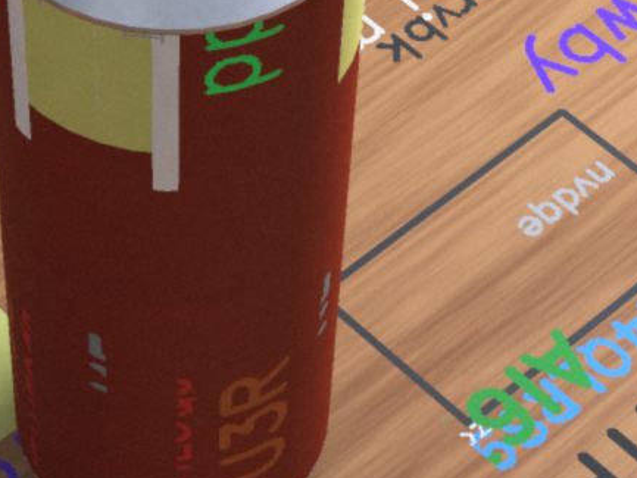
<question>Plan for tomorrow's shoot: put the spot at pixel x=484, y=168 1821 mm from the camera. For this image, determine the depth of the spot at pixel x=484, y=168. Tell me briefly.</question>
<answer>496 mm or so.</answer>
